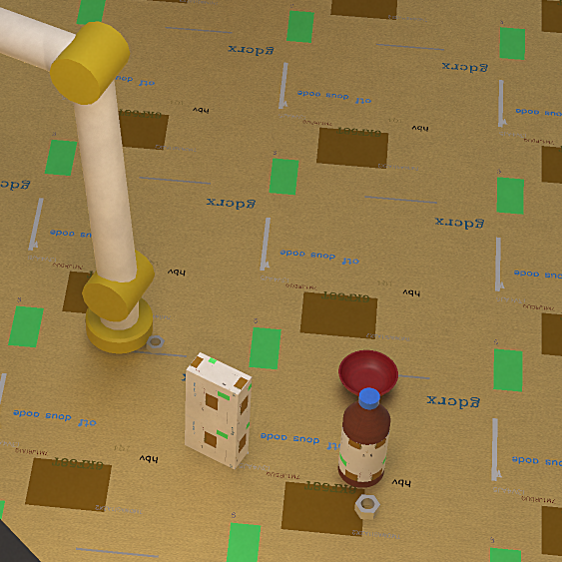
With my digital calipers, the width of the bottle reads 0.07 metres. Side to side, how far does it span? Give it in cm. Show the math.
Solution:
Physical size = 7.0 cm (from the question)
So the width is 7.0 cm.
